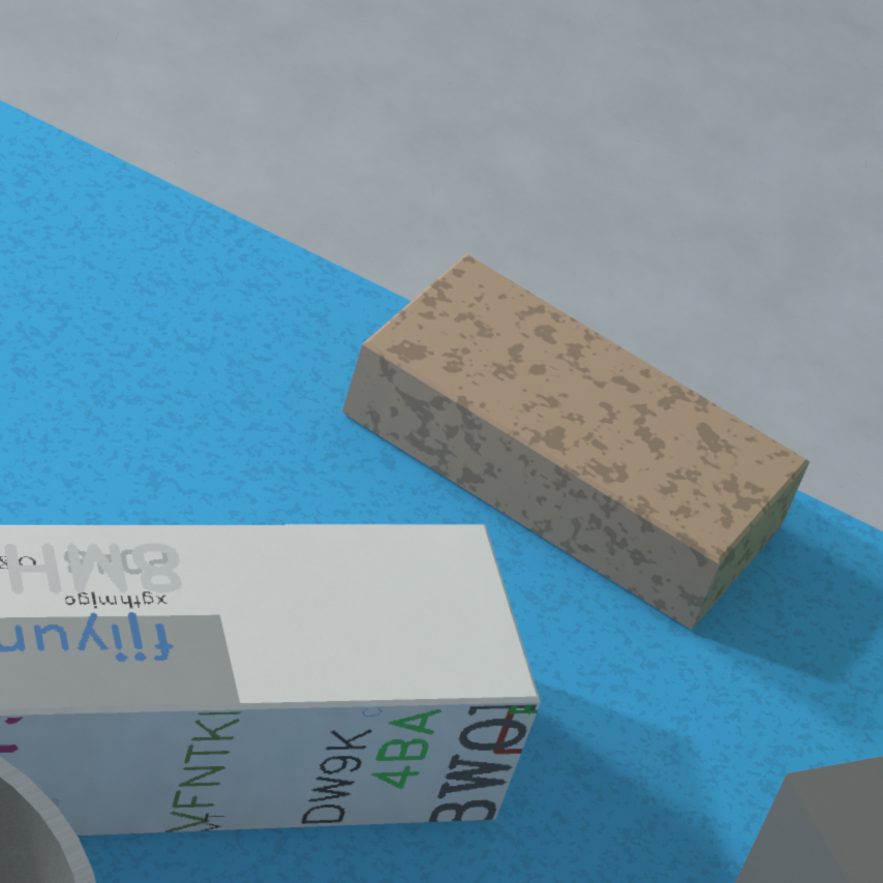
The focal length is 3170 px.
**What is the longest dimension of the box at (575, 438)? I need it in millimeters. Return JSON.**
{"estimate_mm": 92}

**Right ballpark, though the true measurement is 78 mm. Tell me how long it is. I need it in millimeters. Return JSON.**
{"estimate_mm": 78}

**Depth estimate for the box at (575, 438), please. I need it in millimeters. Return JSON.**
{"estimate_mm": 557}

